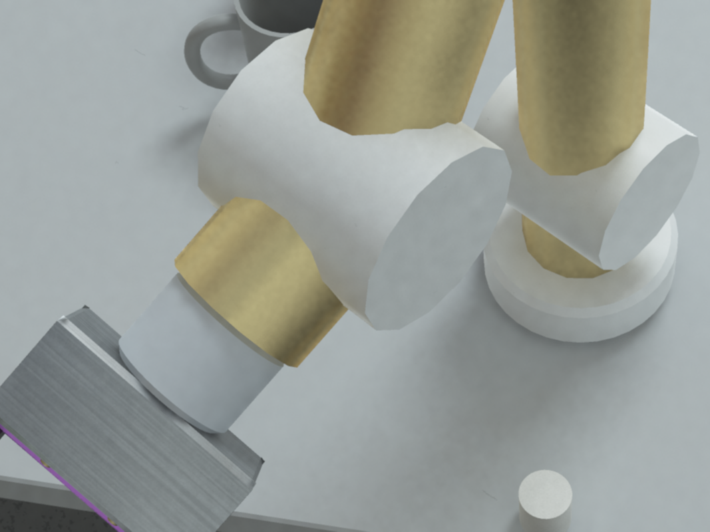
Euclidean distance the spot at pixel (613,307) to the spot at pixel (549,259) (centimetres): 4.4
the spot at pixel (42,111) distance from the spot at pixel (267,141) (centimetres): 48.1
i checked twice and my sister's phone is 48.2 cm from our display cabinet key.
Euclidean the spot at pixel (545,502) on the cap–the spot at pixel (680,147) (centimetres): 19.4
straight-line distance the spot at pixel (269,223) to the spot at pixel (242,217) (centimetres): 1.2
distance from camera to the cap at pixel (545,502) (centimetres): 86.9
